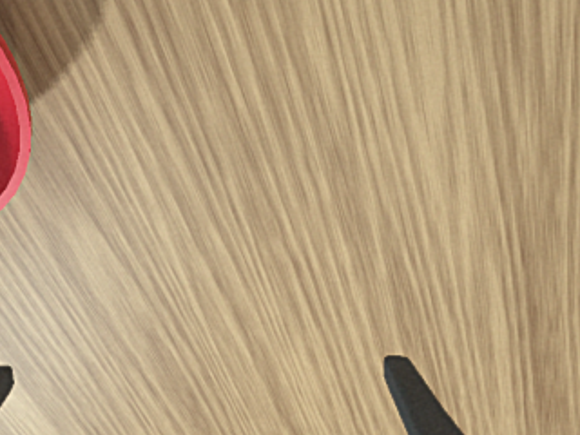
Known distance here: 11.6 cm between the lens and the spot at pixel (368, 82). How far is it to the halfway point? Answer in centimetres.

It works out to 5.8 centimeters.

